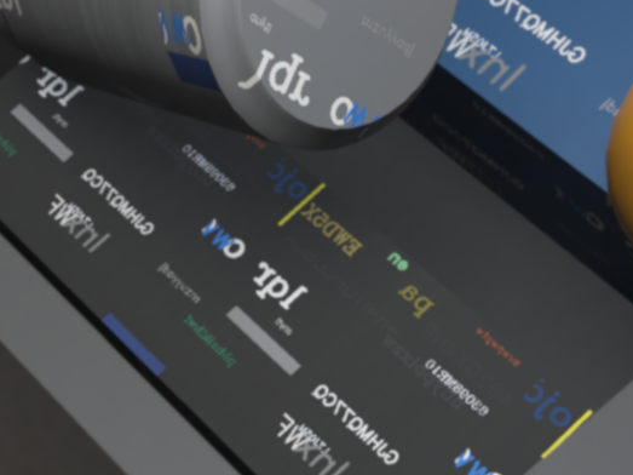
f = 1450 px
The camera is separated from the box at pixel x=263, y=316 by 15 inches.
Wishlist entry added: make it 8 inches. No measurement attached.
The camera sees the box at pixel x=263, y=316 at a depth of 15 inches.
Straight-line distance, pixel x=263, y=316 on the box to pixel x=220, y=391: 1 inch.
